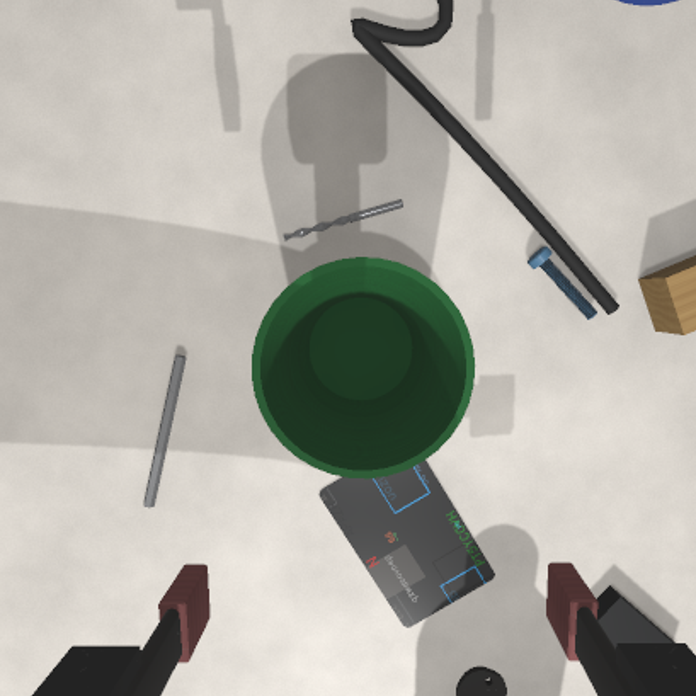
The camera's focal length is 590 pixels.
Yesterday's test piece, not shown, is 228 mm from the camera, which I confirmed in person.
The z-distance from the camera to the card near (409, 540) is 287 mm.
